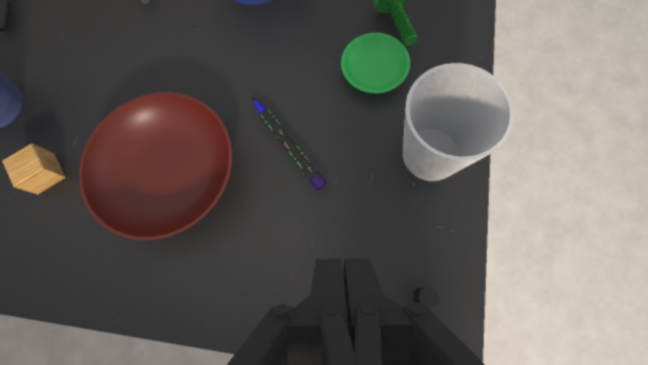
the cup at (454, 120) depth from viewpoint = 15.2 inches
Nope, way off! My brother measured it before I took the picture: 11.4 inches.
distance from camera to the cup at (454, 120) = 11.4 inches
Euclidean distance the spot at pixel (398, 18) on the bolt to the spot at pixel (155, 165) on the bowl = 9.2 inches
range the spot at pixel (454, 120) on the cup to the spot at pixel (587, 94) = 32.3 inches
